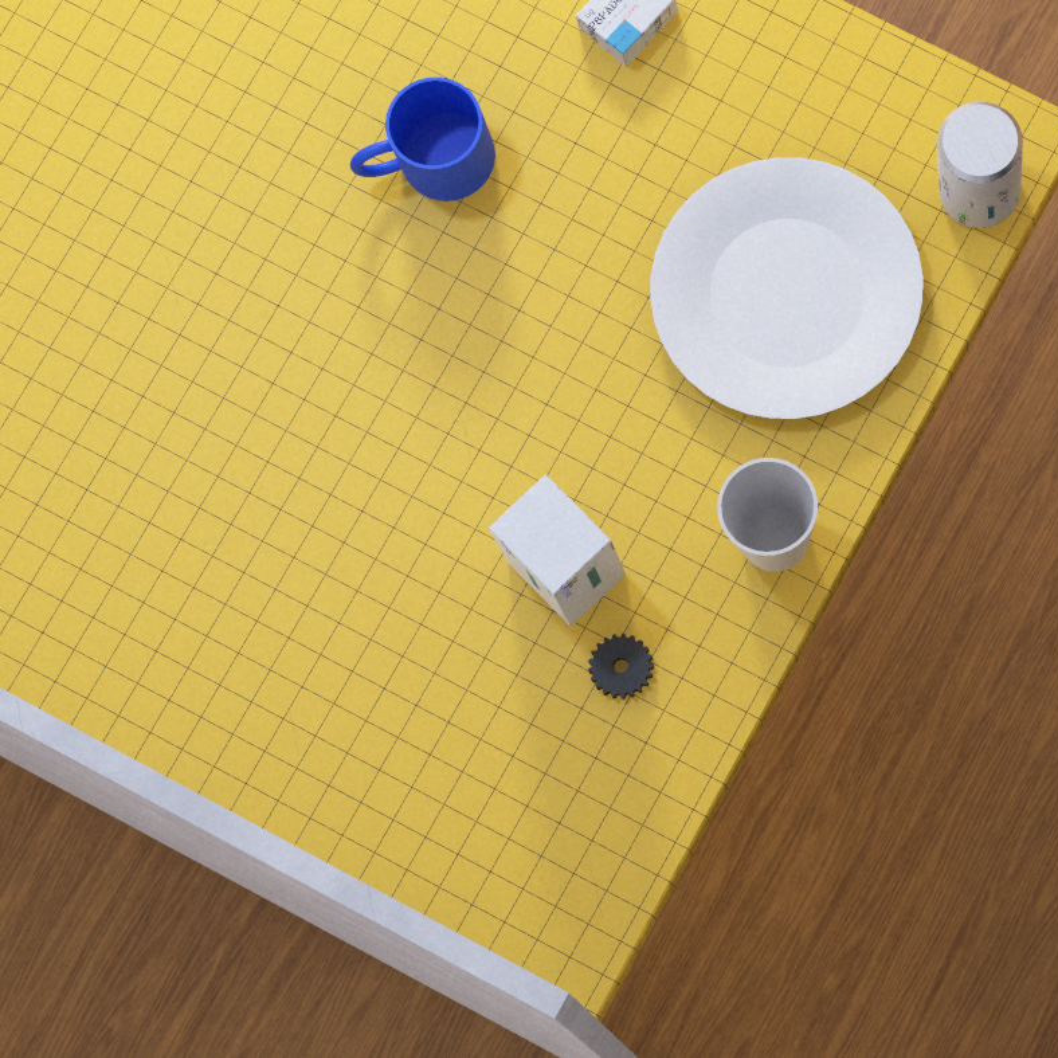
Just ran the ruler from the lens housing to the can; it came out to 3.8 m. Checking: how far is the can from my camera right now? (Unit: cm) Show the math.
Depth ≈ 380.0 cm (as stated)
No estimate is needed, so the answer is 380.0 cm.
